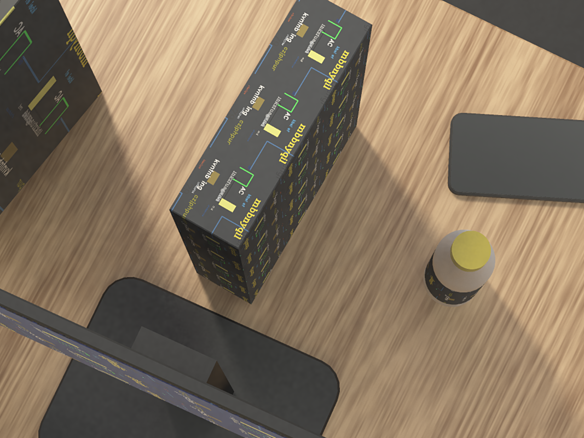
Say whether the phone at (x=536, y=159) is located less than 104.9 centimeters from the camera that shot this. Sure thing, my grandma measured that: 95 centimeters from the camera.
Yep
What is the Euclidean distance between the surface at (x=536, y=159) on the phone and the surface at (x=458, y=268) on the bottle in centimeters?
It comes to 14.4 centimeters.
